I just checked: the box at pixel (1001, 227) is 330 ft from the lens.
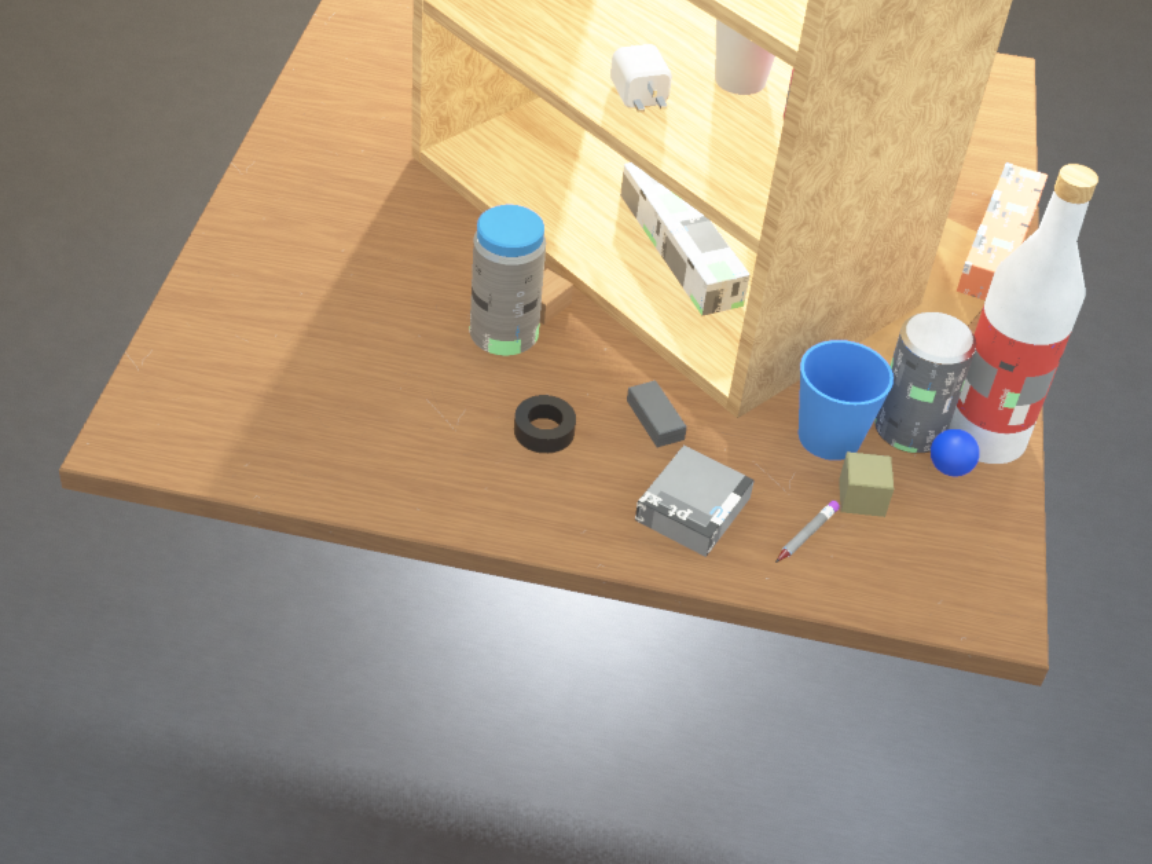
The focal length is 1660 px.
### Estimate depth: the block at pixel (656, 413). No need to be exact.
5 ft.

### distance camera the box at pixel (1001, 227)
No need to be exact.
That 330 ft doesn't fit this picture. I'd estimate 6 ft.

